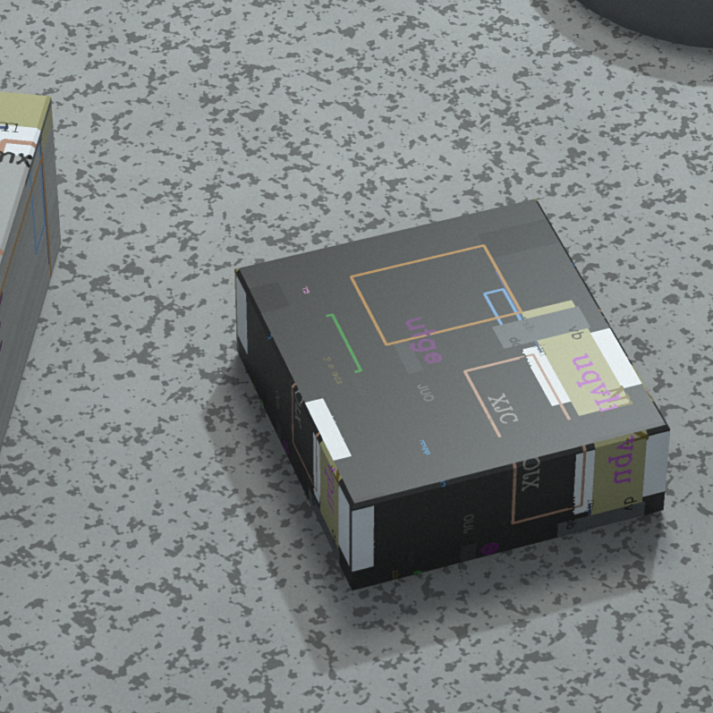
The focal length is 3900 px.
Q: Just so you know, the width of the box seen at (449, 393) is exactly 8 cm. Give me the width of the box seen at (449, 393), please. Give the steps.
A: True size = 8.0 cm (as stated)
There's nothing to calculate: the width is 8.0 cm.
